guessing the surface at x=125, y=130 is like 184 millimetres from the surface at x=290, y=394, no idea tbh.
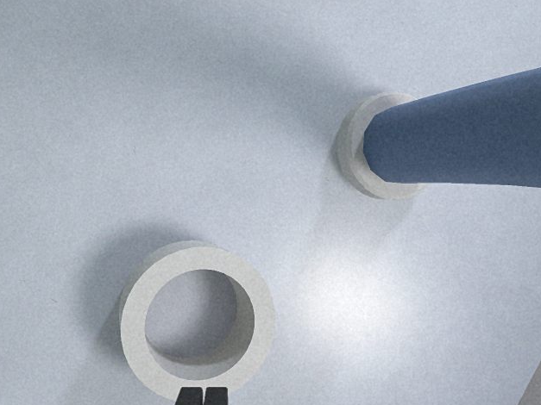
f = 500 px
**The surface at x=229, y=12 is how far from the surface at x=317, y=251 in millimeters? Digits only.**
204

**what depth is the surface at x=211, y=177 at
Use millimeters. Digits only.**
385

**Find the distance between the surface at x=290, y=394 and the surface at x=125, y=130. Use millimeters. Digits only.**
249

